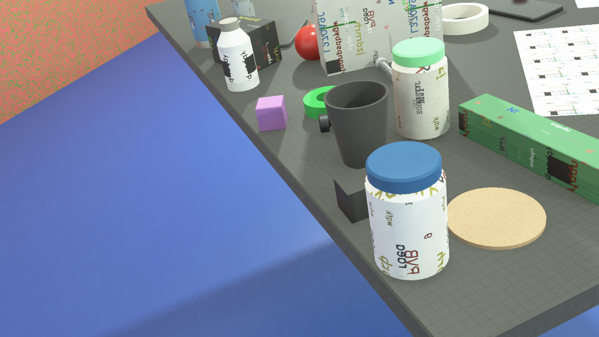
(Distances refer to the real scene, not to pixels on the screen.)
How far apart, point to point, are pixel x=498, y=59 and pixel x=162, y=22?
82cm
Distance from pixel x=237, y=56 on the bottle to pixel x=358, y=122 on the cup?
33.8cm
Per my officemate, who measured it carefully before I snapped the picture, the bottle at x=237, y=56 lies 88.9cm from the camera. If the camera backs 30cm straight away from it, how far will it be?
118.9cm
